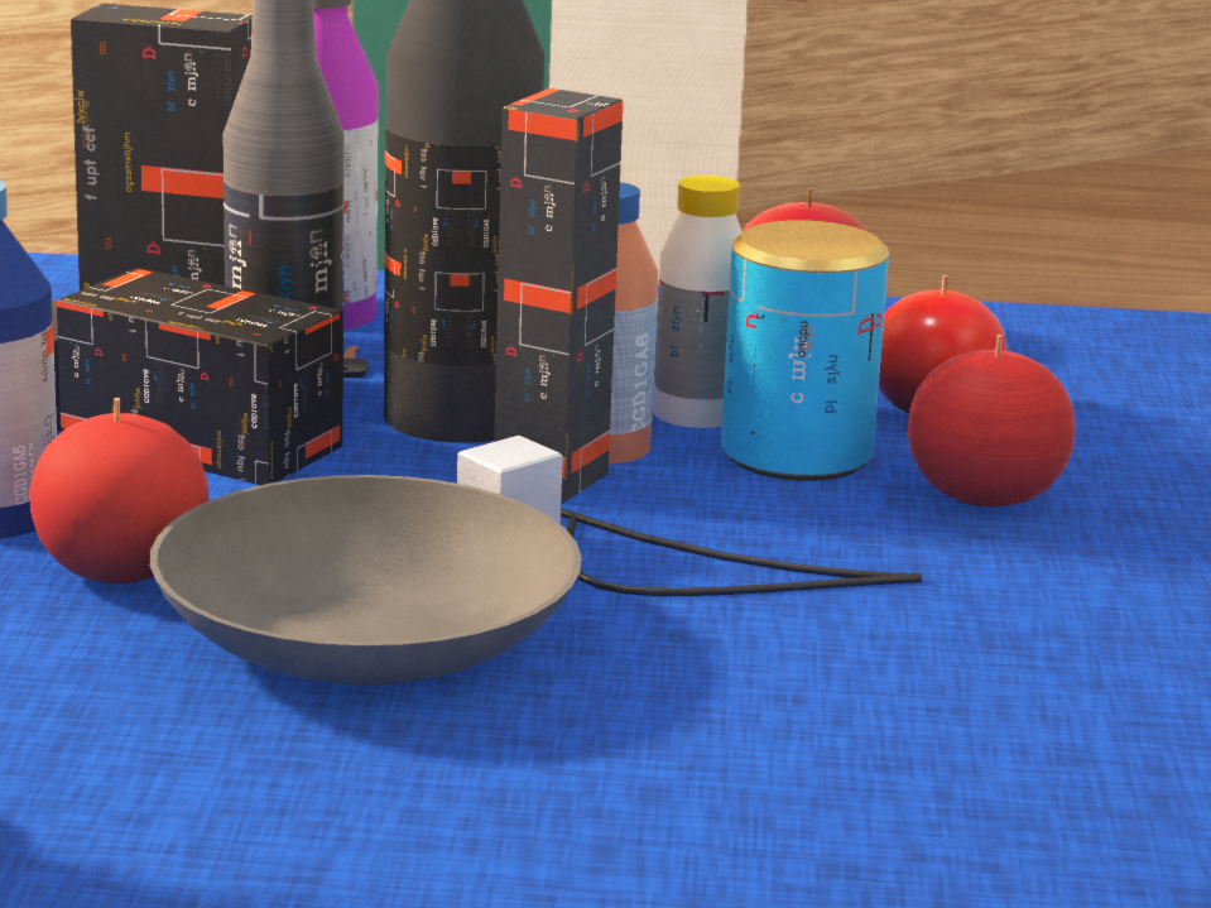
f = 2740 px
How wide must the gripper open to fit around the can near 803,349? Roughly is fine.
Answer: 7 cm
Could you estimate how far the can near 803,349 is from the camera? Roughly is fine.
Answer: 128 cm
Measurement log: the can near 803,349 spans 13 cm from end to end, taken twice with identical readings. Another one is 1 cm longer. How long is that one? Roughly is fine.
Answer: 14 cm
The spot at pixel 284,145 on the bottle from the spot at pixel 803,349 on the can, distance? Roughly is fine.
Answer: 28 cm
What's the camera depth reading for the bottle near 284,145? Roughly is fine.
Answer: 139 cm
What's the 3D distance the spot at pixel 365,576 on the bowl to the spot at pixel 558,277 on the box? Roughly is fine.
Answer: 18 cm
